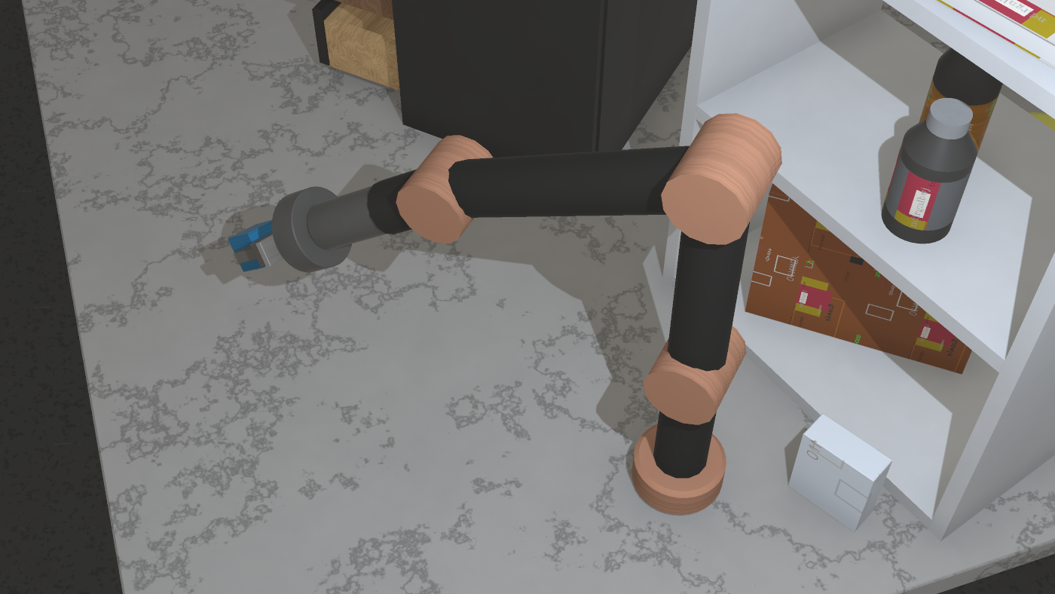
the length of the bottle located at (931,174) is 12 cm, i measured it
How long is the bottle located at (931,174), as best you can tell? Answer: 12 cm.
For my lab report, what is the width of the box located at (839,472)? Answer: 8 cm.
